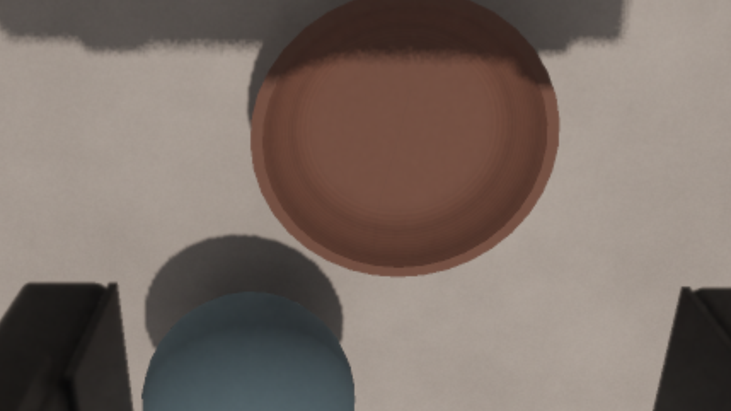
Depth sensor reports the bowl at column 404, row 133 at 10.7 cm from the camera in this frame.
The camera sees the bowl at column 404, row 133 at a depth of 10.7 cm.
